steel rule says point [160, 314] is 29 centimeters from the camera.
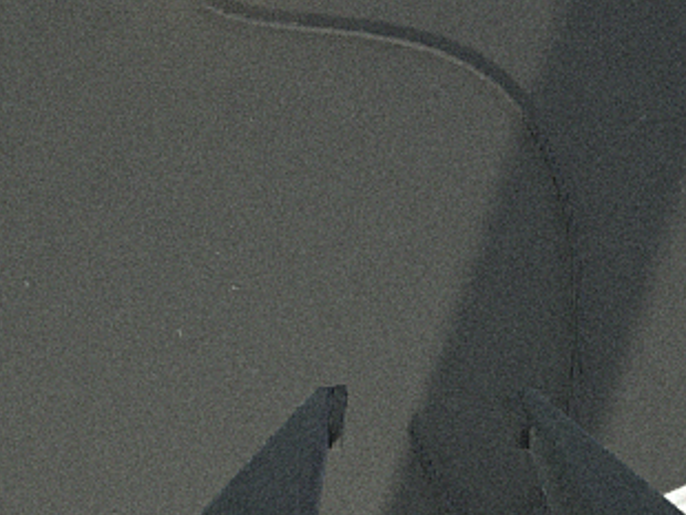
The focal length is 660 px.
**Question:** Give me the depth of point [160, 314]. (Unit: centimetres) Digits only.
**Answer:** 29

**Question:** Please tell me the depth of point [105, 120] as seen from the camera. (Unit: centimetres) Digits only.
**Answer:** 32.6

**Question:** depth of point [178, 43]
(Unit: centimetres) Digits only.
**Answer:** 33.3

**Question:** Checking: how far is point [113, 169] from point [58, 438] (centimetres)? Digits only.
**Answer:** 12.1

